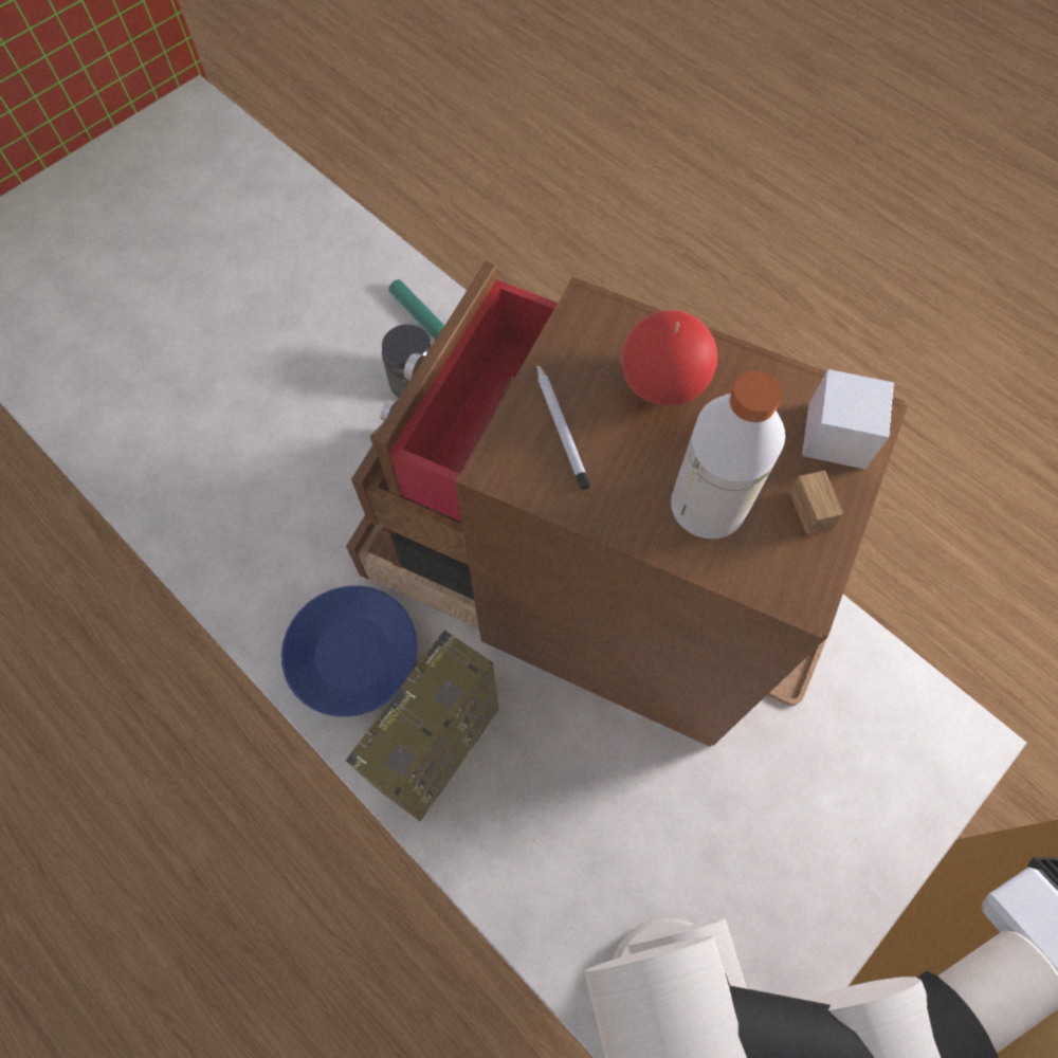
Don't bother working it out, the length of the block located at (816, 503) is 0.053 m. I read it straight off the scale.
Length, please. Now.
Using the given value, 0.053 m.
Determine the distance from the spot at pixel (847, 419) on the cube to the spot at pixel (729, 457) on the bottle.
I get 0.178 m.
